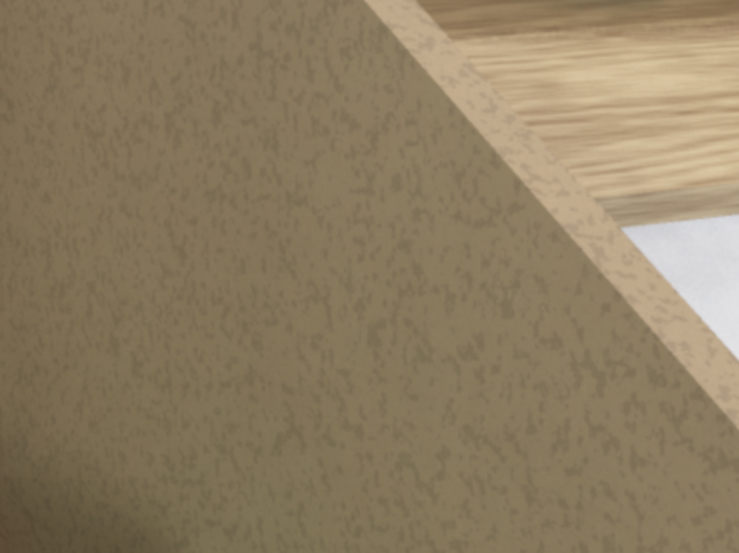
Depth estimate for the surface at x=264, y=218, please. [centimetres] 23.6 cm
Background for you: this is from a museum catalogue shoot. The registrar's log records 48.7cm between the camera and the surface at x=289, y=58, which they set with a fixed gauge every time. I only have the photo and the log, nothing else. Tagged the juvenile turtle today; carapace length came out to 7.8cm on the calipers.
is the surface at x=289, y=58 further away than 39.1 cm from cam yes
